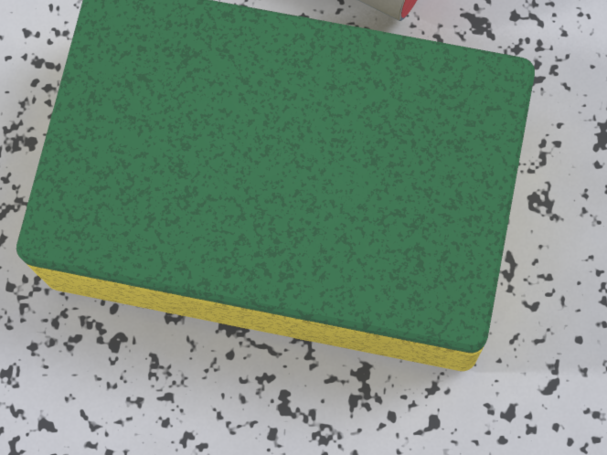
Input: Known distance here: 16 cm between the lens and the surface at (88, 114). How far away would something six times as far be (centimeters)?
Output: 96 cm
